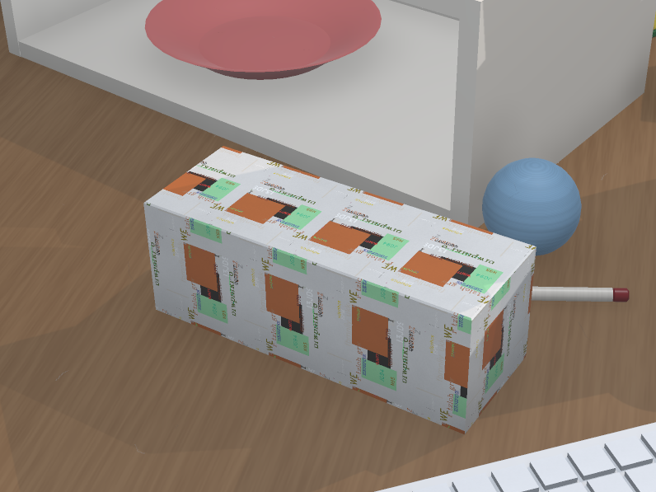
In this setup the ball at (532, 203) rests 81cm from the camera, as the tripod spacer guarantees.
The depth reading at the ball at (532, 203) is 81cm.
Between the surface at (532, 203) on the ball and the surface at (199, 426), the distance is 26.1cm.
